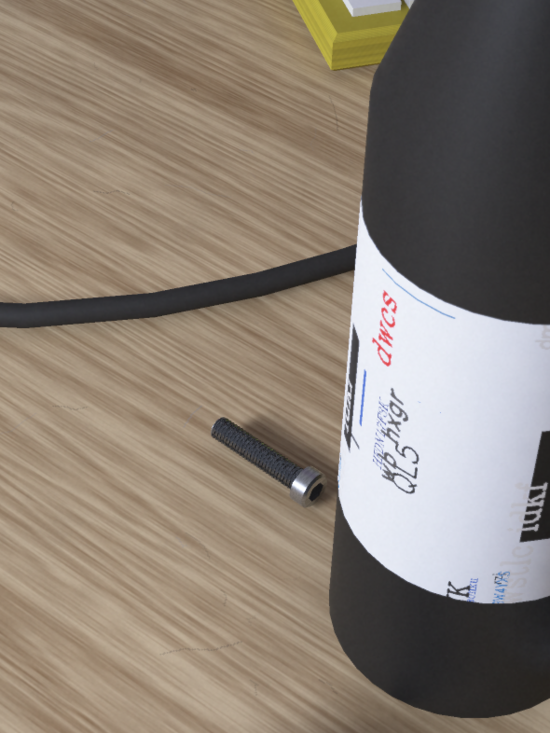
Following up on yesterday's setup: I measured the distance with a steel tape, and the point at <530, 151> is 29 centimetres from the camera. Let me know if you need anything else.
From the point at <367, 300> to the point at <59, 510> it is 14 centimetres.
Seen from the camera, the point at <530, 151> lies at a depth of 29 centimetres.
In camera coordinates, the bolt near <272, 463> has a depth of 45 centimetres.
